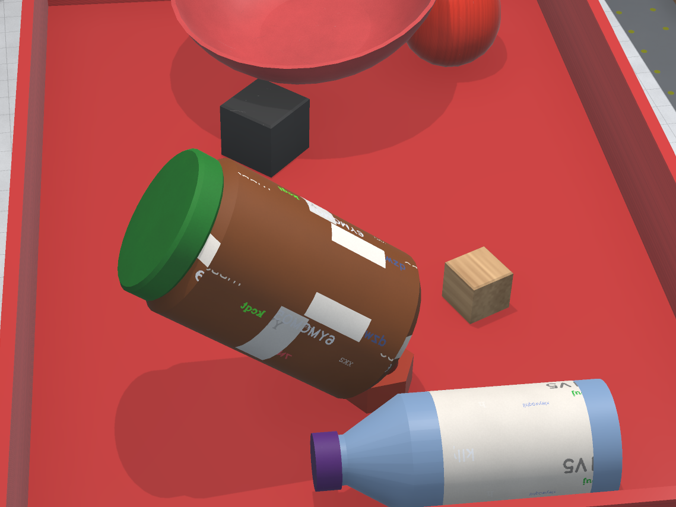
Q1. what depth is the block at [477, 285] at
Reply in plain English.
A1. Estimated at 87.4 cm.

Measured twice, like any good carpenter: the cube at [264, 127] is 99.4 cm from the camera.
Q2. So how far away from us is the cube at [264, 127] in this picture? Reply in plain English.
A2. 99.4 cm from the camera.

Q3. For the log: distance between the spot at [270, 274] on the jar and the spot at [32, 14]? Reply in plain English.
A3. 37.8 cm

